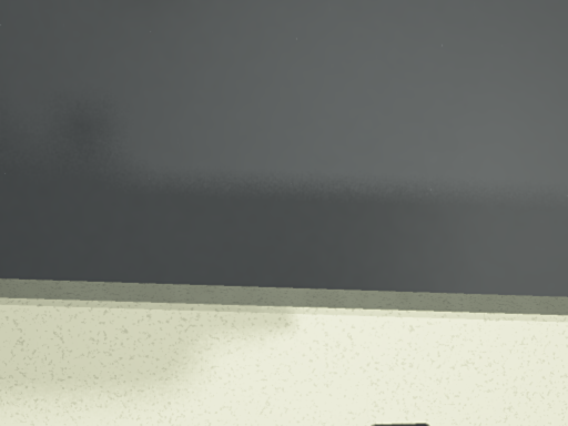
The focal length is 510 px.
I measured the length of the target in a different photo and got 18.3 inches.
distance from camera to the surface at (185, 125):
42.3 inches
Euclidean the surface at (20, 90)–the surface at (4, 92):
1.3 inches
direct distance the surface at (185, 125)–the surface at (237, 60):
6.8 inches
